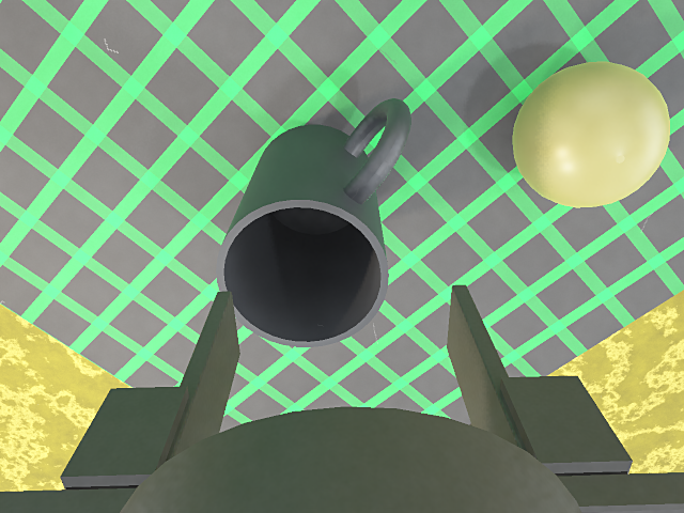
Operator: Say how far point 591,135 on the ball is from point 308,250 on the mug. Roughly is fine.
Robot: Estimated: 0.15m.
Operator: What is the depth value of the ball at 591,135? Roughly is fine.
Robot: Around 0.21m.
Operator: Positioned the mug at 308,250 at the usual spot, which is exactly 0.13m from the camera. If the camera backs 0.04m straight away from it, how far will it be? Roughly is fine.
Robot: Going by the figure you gave, it's 0.17m.
